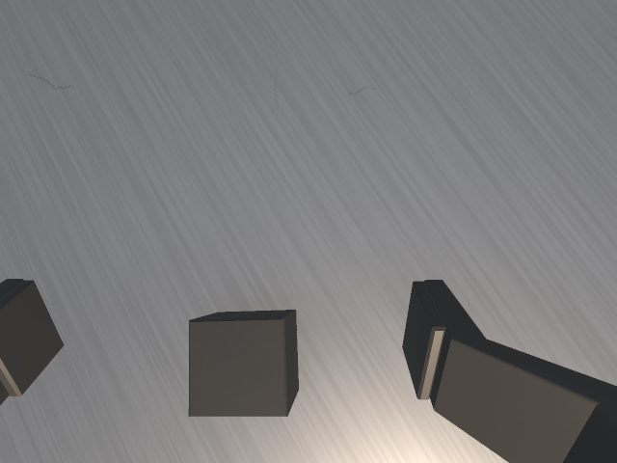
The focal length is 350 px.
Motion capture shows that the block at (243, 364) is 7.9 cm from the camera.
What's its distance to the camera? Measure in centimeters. 7.9
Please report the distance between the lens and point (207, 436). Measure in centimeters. 9.7
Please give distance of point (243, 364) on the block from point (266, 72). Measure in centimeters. 8.5
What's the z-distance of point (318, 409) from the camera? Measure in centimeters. 9.5
